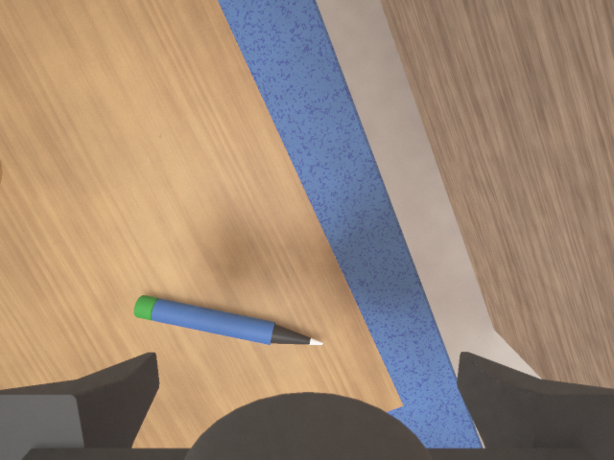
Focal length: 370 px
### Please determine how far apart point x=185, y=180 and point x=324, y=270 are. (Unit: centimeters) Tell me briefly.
About 10.7 cm apart.

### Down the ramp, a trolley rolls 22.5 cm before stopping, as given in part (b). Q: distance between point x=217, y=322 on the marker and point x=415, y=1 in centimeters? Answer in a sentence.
It's about 81.1 cm.

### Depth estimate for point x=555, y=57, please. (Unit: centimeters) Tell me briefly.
About 43 cm from the camera.

